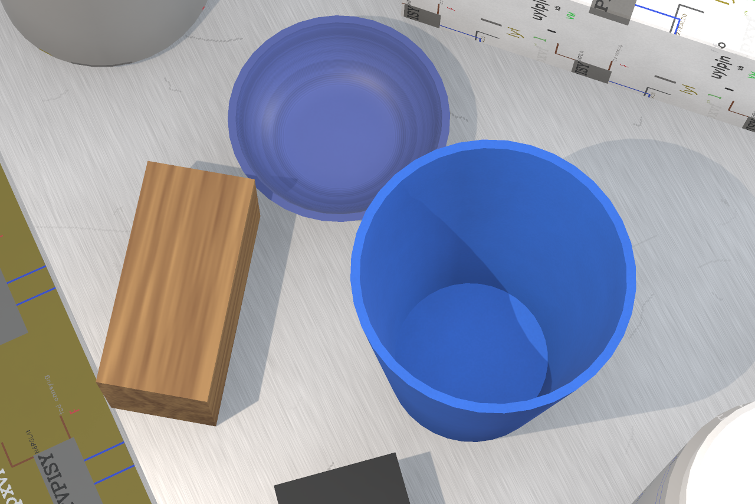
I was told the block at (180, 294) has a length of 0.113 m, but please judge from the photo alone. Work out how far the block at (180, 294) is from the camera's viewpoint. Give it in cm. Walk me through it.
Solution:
Actual span ~ 9.1 cm
Edge pixels: (153, 415), (205, 171)
Apparent span = sqrt((205 - 153)**2 + (415 - 171)**2) = 249 px
Focal length ~ 1720 px
Distance from the camera = focal length * actual span / apparent span = 1720 * 9.1 / 249 = 62.9 cm
